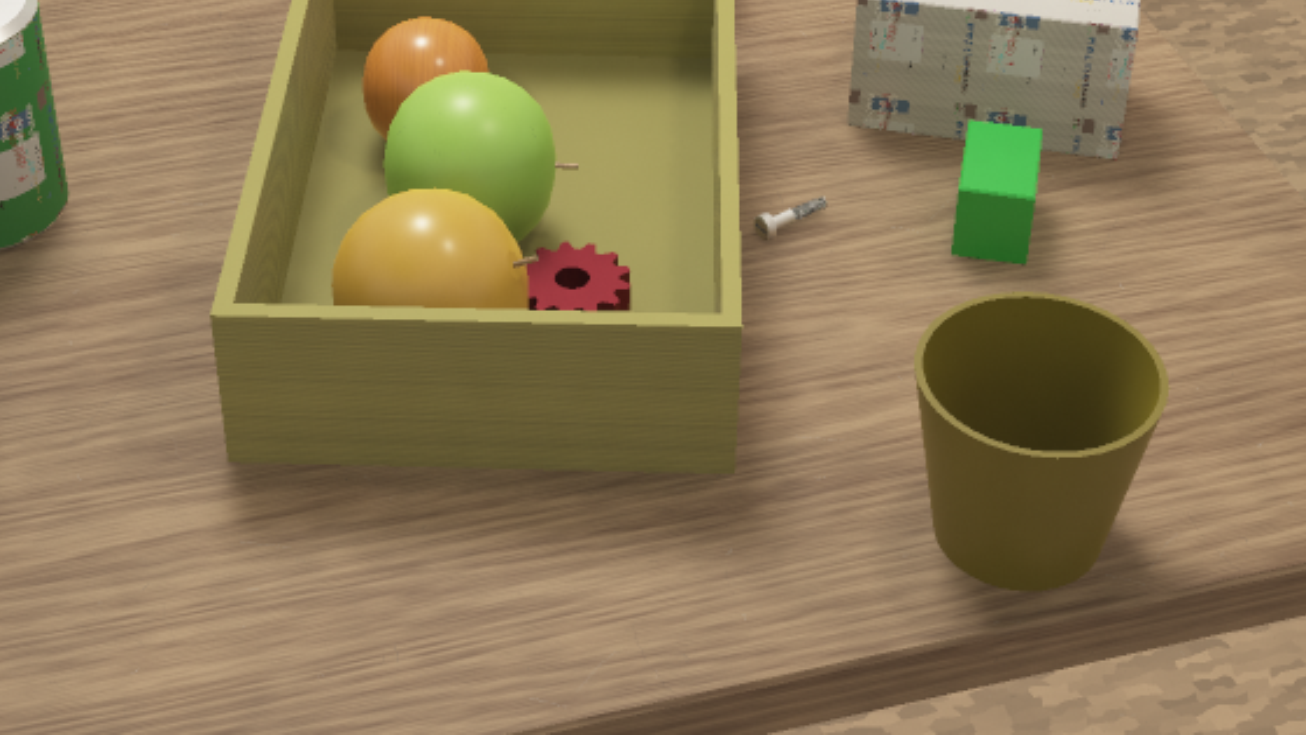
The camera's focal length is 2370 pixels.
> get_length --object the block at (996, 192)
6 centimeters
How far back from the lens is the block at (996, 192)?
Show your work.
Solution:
Physical span = 6.0 cm (your figure)
Edges: (988, 257), (1005, 125)
Span in pixels = √((1005 − 988)² + (257 − 125)²) = 133 px
Depth = focal length × physical span / span in pixels = 2370 × 6.0 / 133 = 106.9 cm
